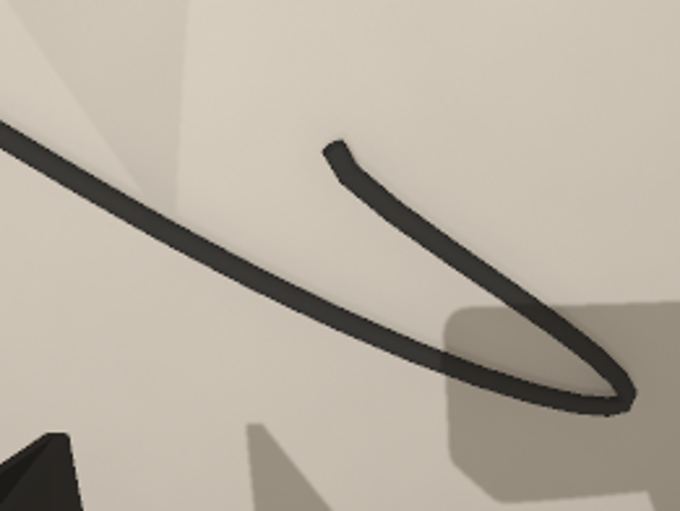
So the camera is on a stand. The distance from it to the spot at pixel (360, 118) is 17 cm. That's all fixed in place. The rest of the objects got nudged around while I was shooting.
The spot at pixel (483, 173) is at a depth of 18 cm.
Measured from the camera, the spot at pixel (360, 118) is 17 cm away.
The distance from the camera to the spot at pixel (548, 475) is 22 cm.
